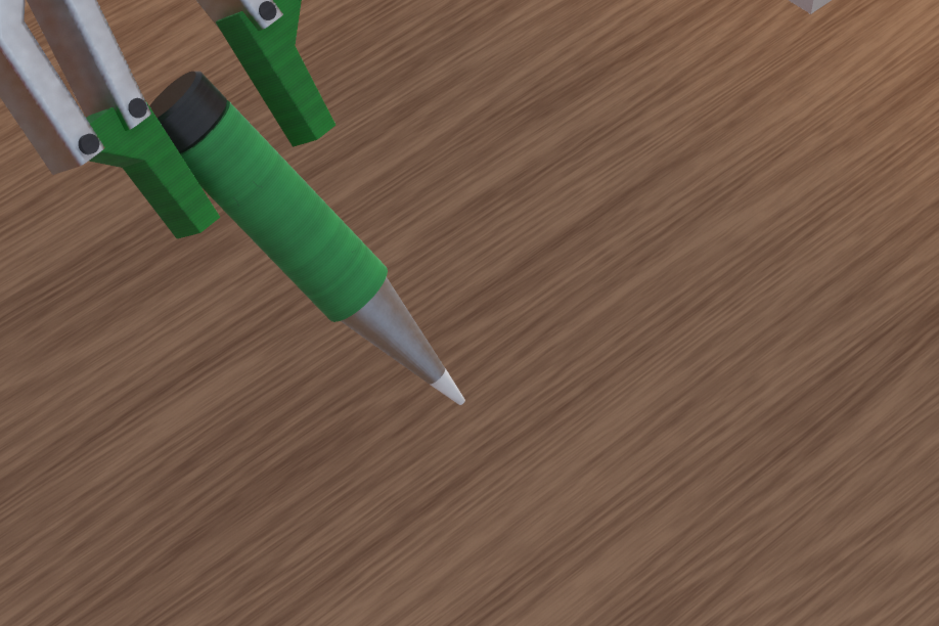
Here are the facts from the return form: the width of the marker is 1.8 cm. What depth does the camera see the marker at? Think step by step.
Real size ≈ 1.8 cm (as stated)
Opposite edges: (285, 273), (341, 220)
Size in pixels = √((341 − 285)² + (273 − 220)²) = 77 px
Focal length ≈ 2640 px
Depth = focal length × real size ÷ size in pixels = 2640 × 1.8 ÷ 77 = 61.7 cm
